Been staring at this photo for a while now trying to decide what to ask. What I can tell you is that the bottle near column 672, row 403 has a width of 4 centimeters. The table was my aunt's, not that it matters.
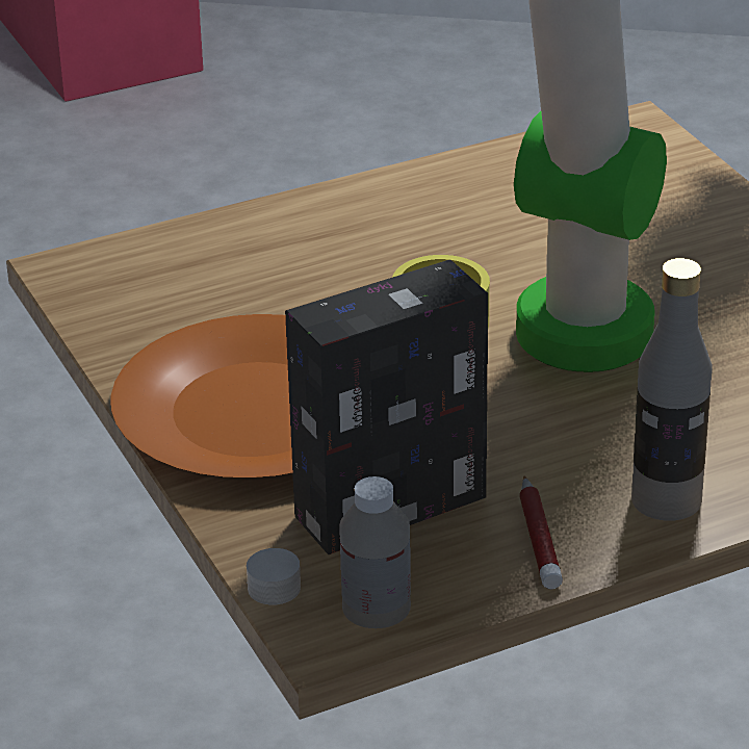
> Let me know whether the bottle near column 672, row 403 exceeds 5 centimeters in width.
no
